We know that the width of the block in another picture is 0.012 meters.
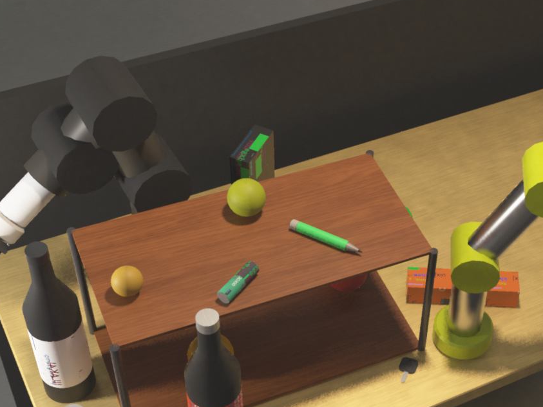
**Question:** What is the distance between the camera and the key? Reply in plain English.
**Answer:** The z-distance from the camera to the key is 1.76 meters.

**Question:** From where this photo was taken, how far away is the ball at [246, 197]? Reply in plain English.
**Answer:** The depth of the ball at [246, 197] is 1.6 meters.

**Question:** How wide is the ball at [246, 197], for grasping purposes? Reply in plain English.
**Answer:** The width across the ball at [246, 197] works out to 0.05 meters.

